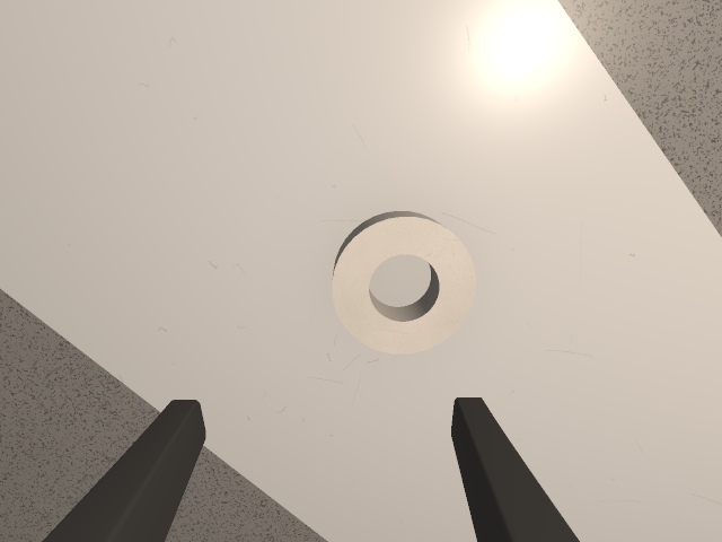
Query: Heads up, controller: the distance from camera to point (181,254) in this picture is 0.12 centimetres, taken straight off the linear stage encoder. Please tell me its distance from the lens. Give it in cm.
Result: Roughly 19 centimetres. The 0.12 centimetres figure must have the wrong number or unit.
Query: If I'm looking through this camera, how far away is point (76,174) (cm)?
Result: about 18 centimetres
